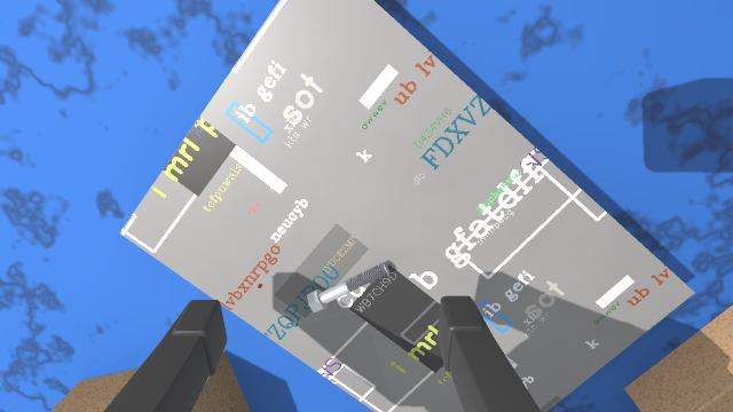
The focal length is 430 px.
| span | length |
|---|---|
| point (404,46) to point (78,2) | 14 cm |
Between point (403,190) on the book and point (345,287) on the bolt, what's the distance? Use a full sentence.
Taking depth into account, point (403,190) on the book and point (345,287) on the bolt are 4.7 cm apart.
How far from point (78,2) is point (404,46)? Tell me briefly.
Point (404,46) and point (78,2) are 14 cm apart.
